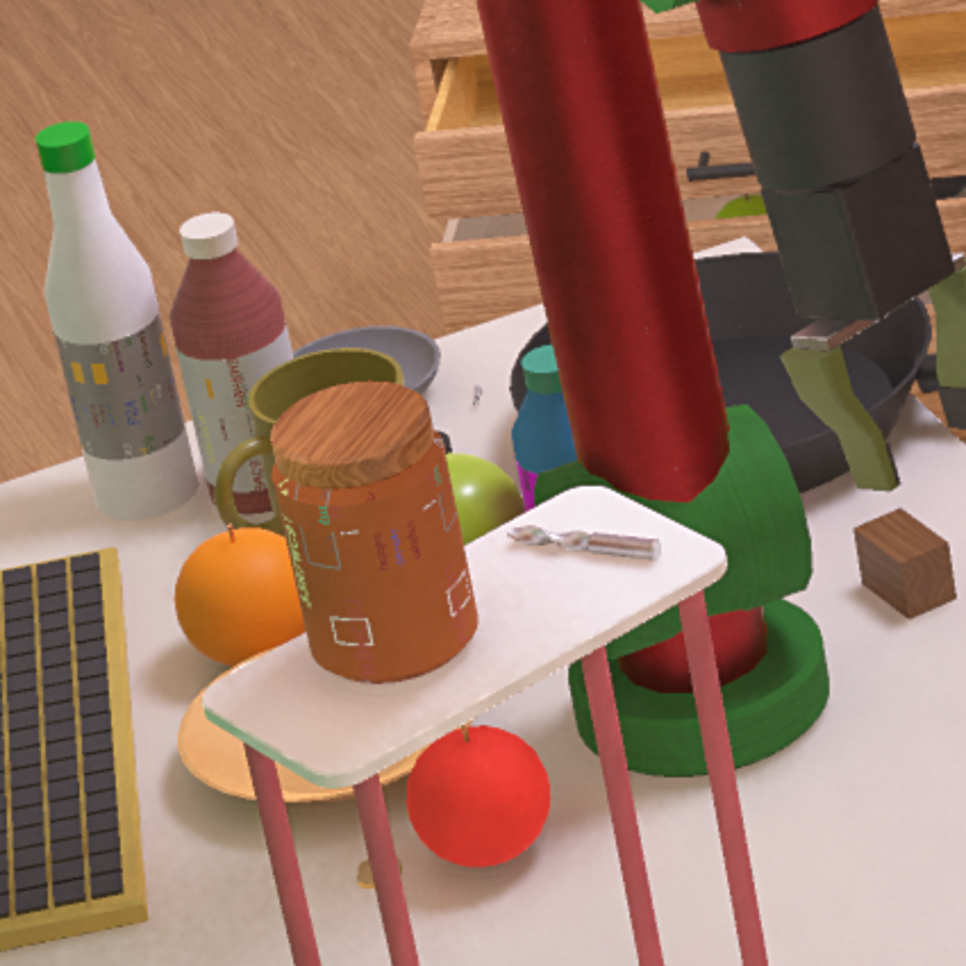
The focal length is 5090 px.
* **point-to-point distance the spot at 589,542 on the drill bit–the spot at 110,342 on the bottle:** 0.67 metres.
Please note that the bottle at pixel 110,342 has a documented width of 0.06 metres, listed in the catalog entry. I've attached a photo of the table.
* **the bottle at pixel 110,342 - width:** 0.06 metres.
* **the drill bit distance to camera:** 2.31 metres.
